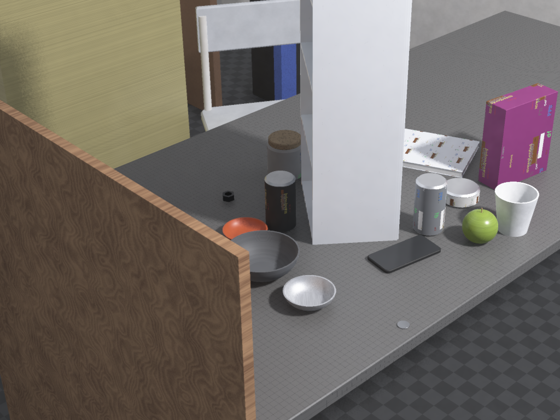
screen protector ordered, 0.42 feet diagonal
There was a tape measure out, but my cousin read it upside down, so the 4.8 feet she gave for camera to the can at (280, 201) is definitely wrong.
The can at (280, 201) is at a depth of 6.6 feet.
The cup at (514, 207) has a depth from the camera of 6.5 feet.
